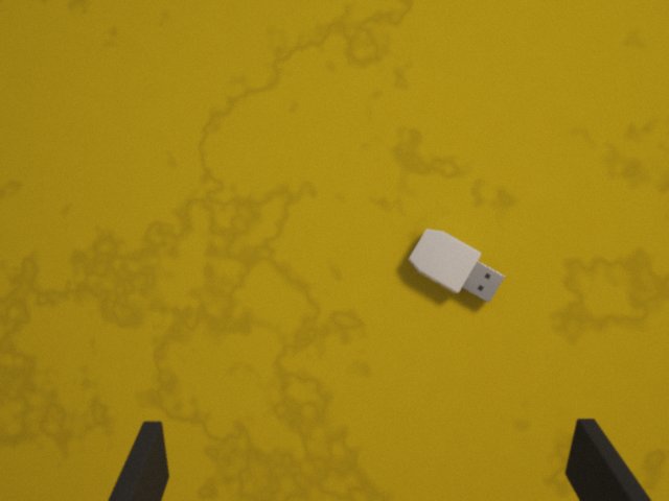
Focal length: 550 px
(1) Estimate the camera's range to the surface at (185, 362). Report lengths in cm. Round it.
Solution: 23cm
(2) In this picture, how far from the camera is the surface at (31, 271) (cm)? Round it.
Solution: 24cm
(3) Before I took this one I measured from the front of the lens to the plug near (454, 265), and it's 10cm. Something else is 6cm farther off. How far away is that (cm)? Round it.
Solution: 16cm
